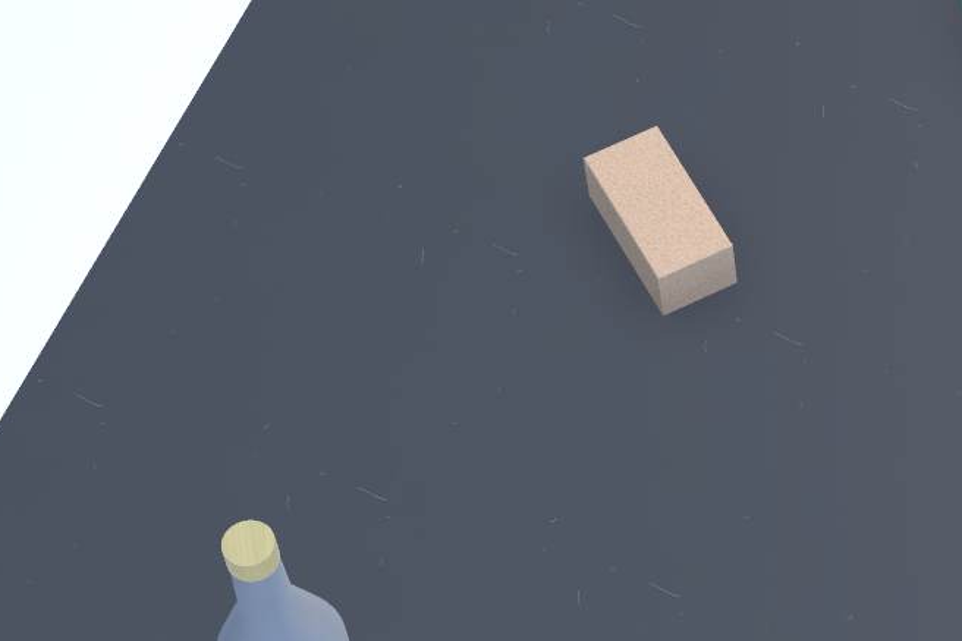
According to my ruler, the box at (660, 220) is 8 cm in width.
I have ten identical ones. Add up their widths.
80 cm.
